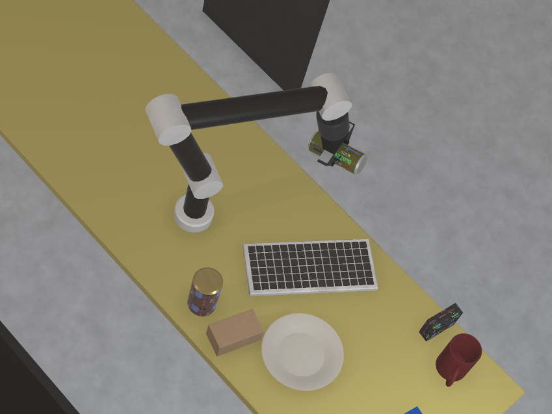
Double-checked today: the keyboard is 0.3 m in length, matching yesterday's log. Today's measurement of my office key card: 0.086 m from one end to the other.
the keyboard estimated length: 0.3 m
